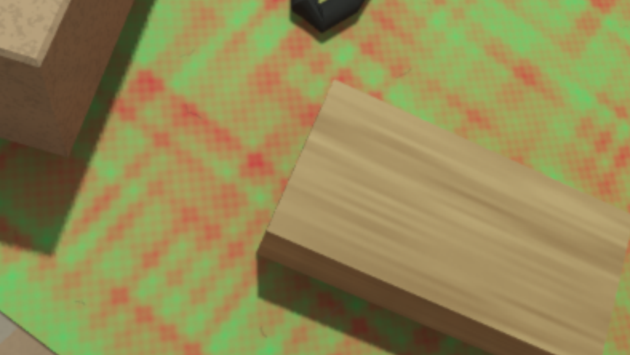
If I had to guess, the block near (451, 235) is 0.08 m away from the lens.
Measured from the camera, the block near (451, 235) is 0.14 m away.
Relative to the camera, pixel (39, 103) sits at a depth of 0.13 m.
